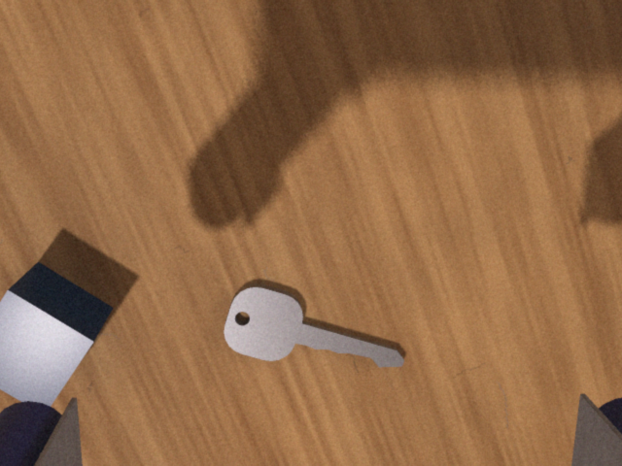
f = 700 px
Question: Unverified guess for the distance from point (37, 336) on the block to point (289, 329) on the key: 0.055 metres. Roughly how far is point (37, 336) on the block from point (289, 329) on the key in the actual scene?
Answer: Around 0.064 metres.

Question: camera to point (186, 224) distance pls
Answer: Around 0.185 metres.

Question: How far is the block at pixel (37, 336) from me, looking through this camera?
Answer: Around 0.165 metres.

